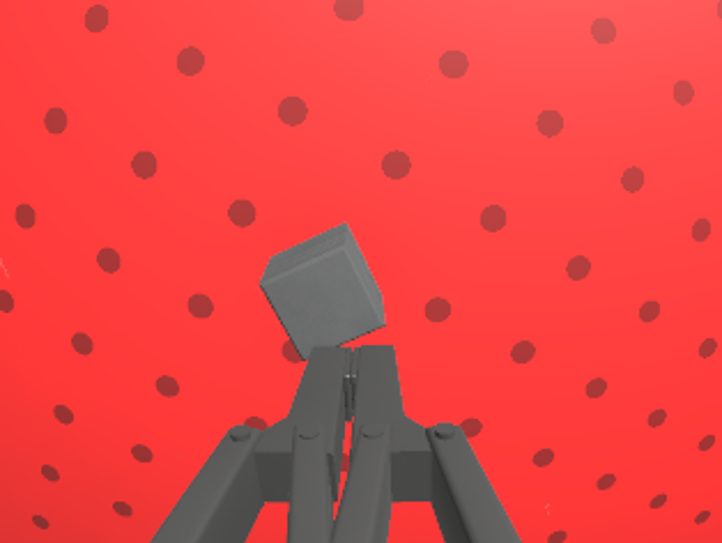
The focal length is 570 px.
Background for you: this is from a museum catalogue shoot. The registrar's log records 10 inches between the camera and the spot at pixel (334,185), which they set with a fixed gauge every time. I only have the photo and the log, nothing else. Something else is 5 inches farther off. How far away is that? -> 15 inches
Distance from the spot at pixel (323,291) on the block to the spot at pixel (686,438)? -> 9.8 inches
